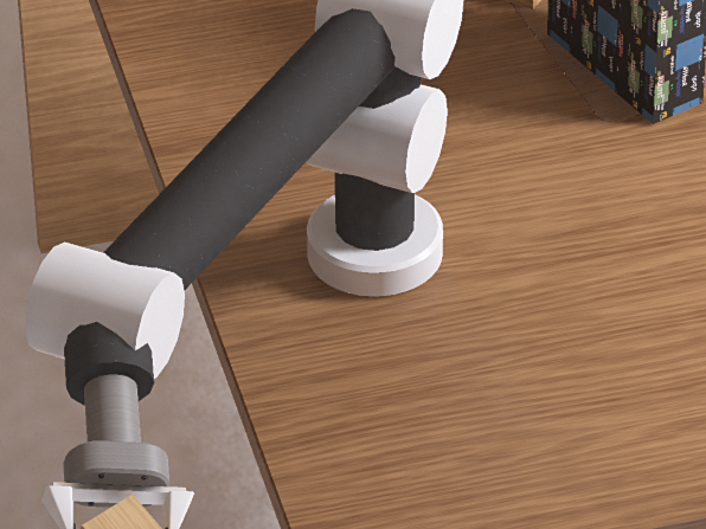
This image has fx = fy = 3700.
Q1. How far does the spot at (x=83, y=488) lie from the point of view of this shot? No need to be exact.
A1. 2.9 m

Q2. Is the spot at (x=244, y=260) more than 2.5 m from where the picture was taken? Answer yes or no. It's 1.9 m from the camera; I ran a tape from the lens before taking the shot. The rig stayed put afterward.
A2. no

